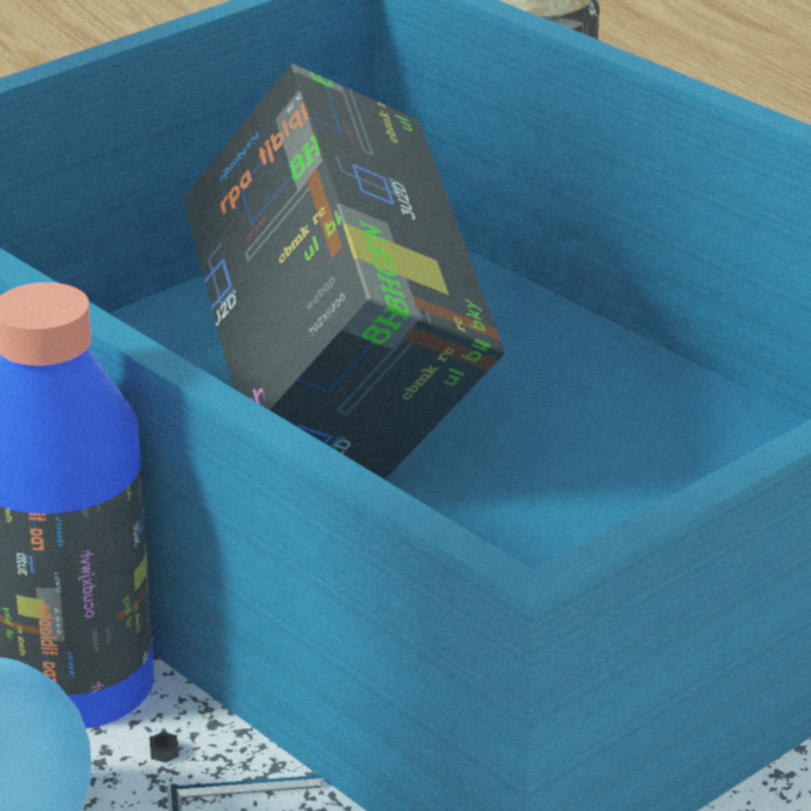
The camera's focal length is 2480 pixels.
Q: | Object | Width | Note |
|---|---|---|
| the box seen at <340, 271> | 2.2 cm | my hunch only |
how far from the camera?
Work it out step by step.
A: Real span ≈ 9.9 cm
Opposite edges: (215, 317), (458, 227)
Span in pixels = √((458 - 215)² + (317 - 227)²) = 259 px
Distance = focal length × real span / span in pixels = 2480 × 9.9 / 259 = 94.8 cm
